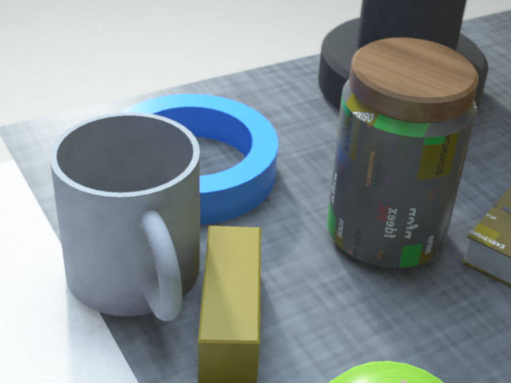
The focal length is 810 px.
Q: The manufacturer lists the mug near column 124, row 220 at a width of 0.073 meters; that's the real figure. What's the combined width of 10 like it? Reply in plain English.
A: That would be 0.73 meters.
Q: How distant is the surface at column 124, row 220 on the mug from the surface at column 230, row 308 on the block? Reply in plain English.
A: Straight line: 0.069 meters.
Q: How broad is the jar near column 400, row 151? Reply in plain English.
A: 0.073 meters
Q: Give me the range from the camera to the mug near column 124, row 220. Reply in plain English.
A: The camera is 0.406 meters from the mug near column 124, row 220.
